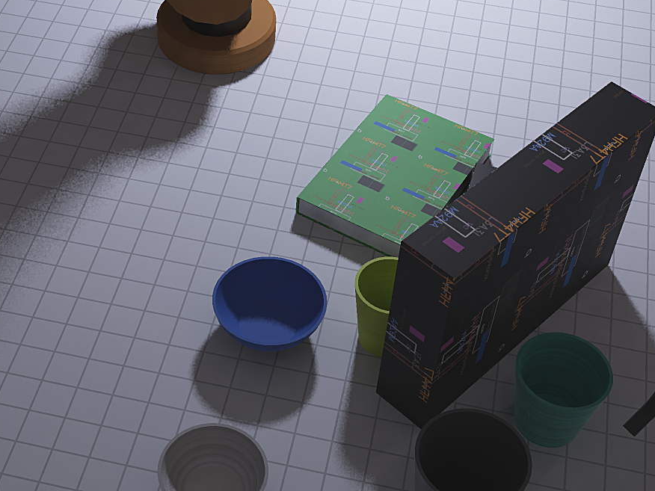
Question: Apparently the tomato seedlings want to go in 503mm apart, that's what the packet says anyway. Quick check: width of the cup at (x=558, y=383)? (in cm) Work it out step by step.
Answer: Depth ≈ 103.4 cm
Endpoints: (515, 388), (609, 391)
Size in the image = √((609 − 515)² + (391 − 388)²) = 94 px
Focal length ≈ 1220 px
Physical size = depth × size in the image ÷ focal length = 103.4 × 94 ÷ 1220 = 8.0 cm
